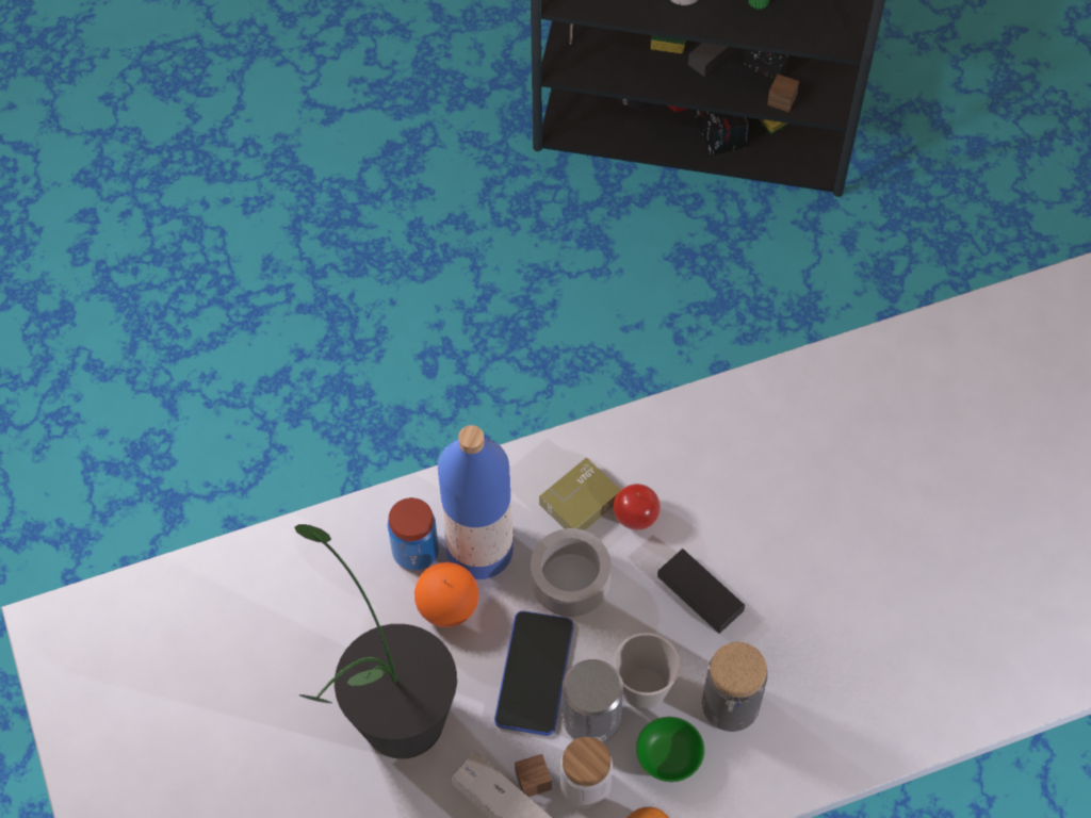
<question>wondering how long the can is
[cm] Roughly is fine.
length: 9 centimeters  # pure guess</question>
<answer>10</answer>
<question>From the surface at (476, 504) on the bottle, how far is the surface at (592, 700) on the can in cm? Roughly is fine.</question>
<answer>28</answer>
